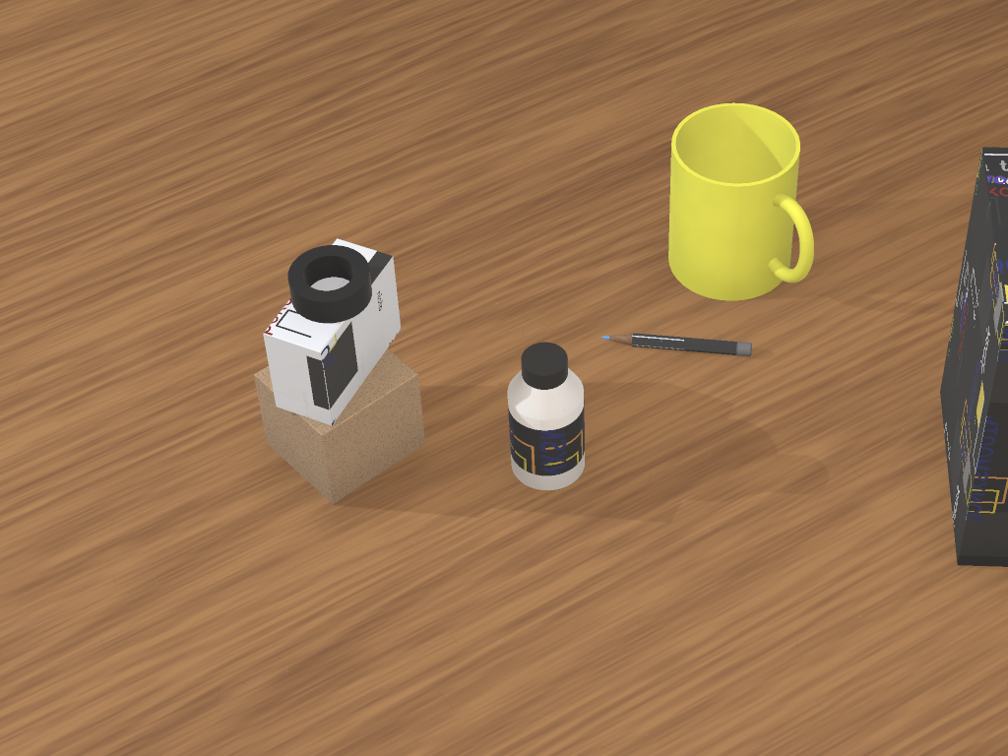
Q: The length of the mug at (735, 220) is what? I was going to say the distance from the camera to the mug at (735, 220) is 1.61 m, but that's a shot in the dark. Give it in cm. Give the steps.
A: Depth ≈ 146.7 cm
Opposite edges: (741, 103), (741, 299)
Apparent span = 299 − 103 = 196 px
Focal length ≈ 2040 px
True span = depth × apparent span / focal length = 146.7 × 196 / 2040 = 14.1 cm
